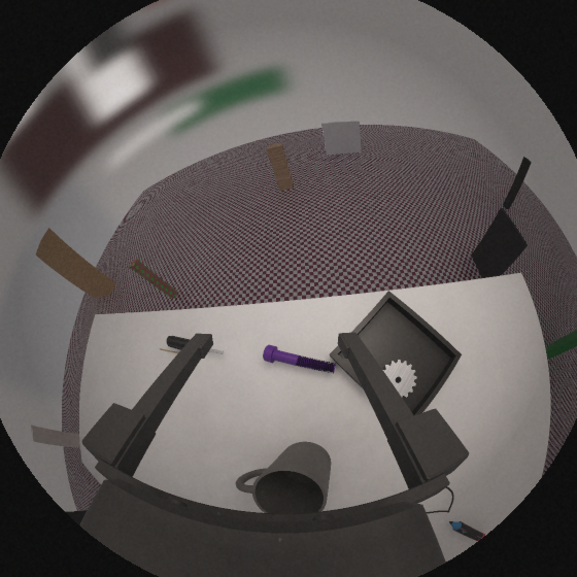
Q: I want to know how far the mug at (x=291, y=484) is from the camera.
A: About 0.163 meters.
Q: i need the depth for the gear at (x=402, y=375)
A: About 0.206 meters.
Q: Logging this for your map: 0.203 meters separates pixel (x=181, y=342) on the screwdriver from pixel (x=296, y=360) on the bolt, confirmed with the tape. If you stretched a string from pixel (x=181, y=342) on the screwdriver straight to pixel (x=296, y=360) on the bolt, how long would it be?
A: 0.203 meters.
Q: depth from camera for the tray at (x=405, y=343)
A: About 0.237 meters.
